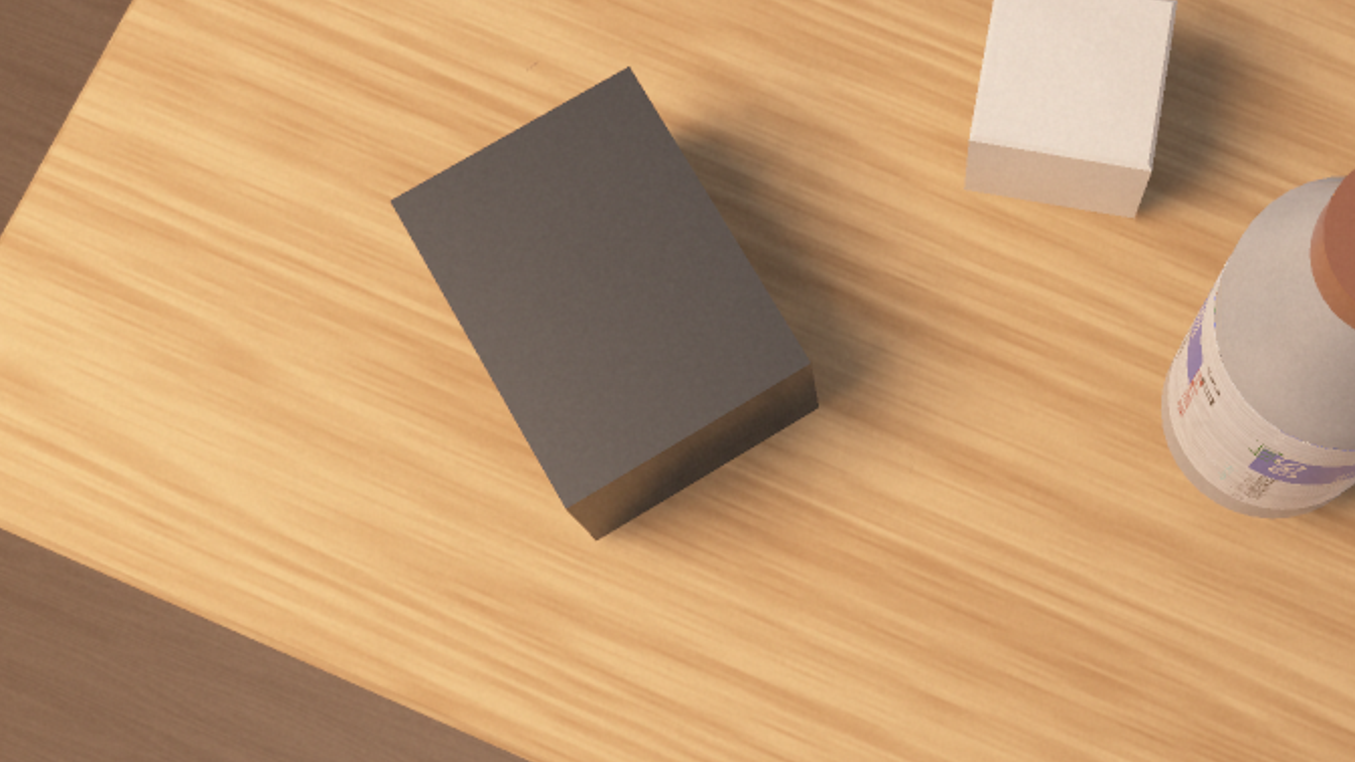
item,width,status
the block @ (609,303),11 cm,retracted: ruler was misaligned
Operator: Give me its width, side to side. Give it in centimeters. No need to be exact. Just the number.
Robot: 6
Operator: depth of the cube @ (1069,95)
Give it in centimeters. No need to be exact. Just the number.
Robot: 50
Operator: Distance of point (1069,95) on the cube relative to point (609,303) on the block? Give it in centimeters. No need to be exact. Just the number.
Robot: 11
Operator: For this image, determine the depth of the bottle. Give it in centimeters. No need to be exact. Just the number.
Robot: 39
